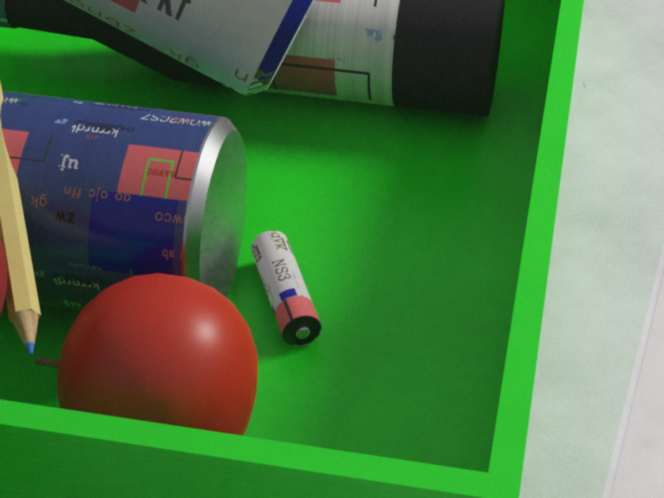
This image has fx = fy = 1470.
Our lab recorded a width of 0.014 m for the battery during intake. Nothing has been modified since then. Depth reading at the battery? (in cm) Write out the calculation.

Actual size ~ 1.4 cm (your figure)
Edges: (267, 294), (303, 281)
Size in pixels = sqrt((303 - 267)**2 + (294 - 281)**2) = 38 px
Depth = focal length * actual size / size in pixels = 1470 * 1.4 / 38 = 54.2 cm
